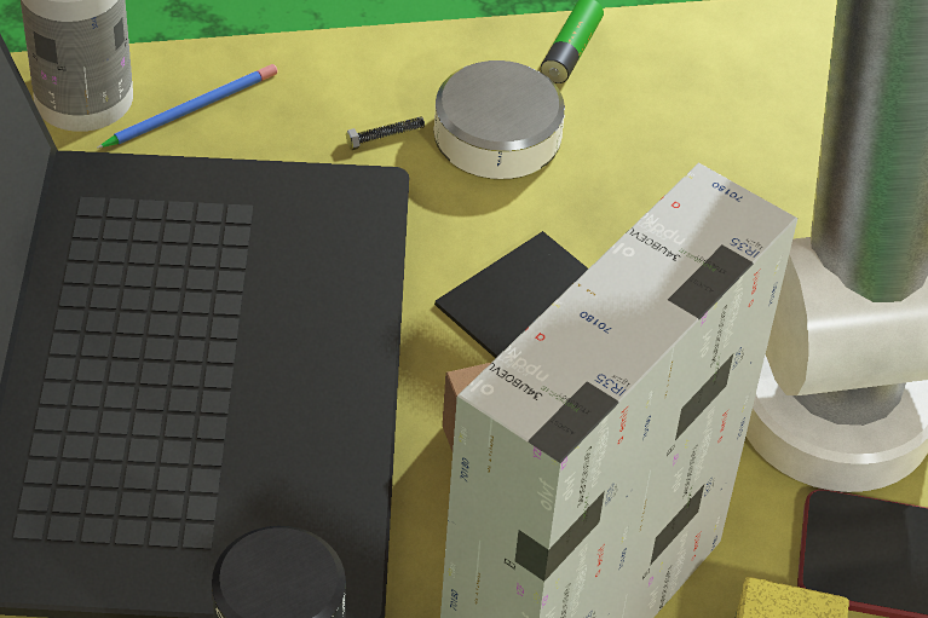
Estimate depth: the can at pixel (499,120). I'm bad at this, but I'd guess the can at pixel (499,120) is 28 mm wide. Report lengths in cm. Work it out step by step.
Real span ≈ 8.3 cm
Opposite edges: (434, 120), (563, 120)
Span in pixels = 563 - 434 = 129 px
Focal length ≈ 2160 px
Depth = focal length · real span / span in pixels = 2160 · 8.3 / 129 = 139.0 cm
